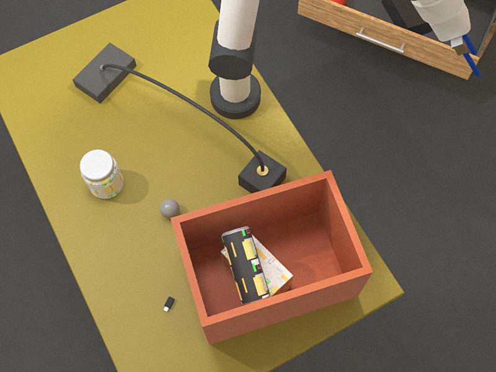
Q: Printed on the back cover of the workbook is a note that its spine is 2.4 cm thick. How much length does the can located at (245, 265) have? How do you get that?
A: Depth ≈ 111.6 cm
Edges: (234, 229), (256, 301)
Size in the image = √((256 - 234)² + (301 - 229)²) = 75 px
Focal length ≈ 640 px
Physical size = depth × size in the image / focal length = 111.6 × 75 / 640 = 13.1 cm
